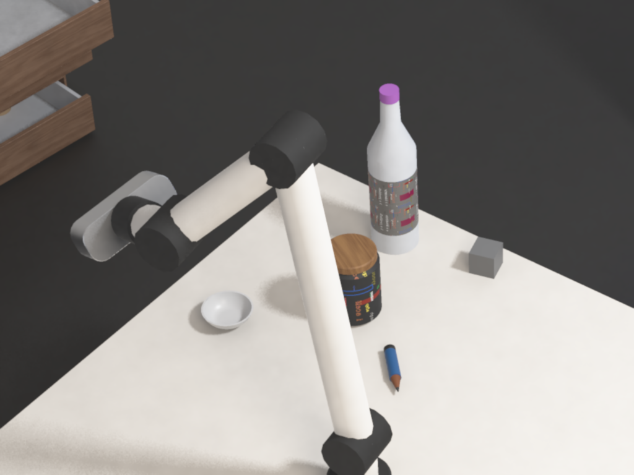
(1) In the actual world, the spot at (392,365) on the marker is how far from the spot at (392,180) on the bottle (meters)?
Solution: 0.3 m
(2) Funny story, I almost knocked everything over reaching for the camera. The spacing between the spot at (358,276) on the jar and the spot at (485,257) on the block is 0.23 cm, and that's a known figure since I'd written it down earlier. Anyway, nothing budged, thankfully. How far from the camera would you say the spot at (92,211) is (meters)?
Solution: 3.34 m
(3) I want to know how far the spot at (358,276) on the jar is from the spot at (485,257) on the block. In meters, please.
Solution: I think there's been a mix-up: it looks like 0.23 m, not 0.23 cm.
